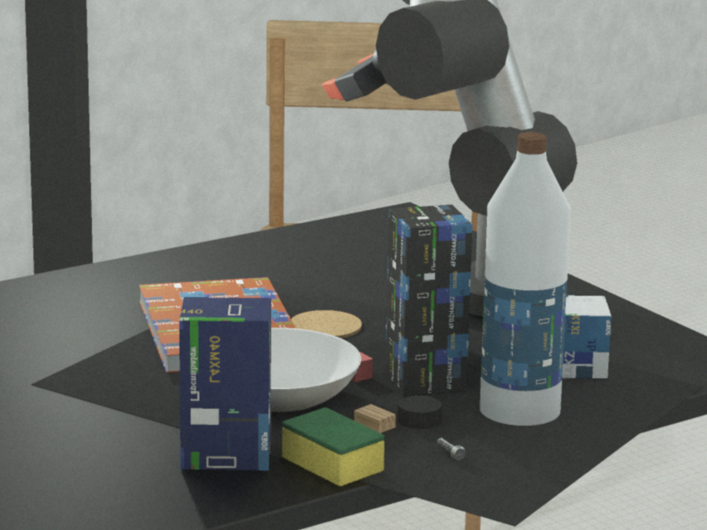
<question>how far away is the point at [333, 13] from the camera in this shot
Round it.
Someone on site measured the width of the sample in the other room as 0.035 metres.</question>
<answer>about 5.5 metres</answer>
